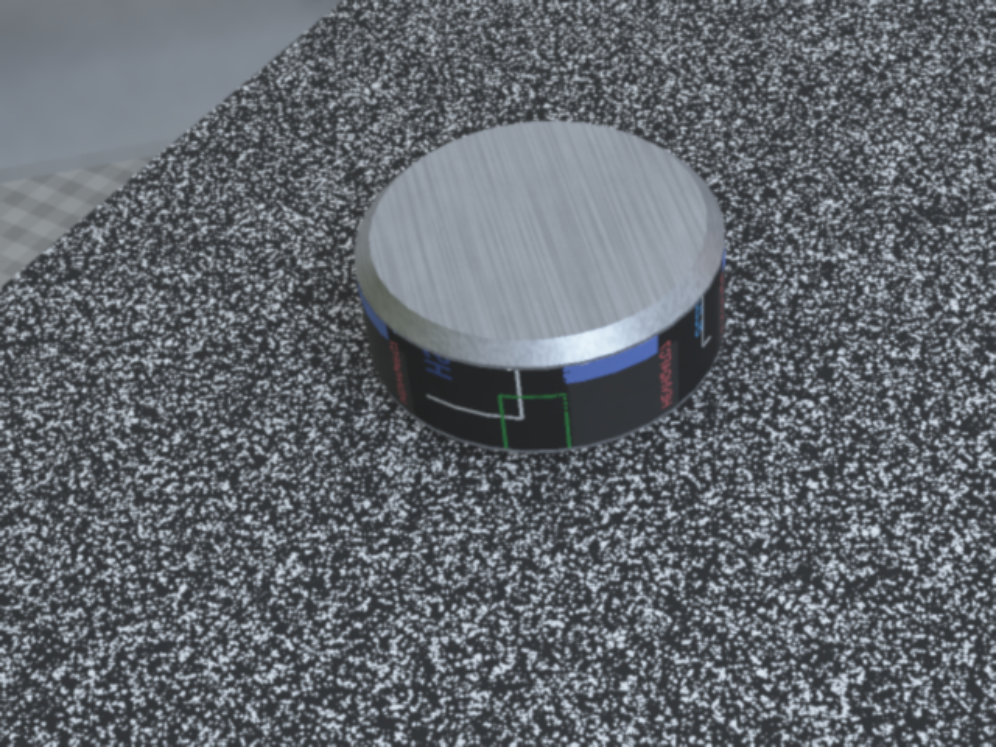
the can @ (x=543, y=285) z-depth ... 16 inches.
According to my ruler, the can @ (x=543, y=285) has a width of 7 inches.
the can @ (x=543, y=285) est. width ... 7 inches.
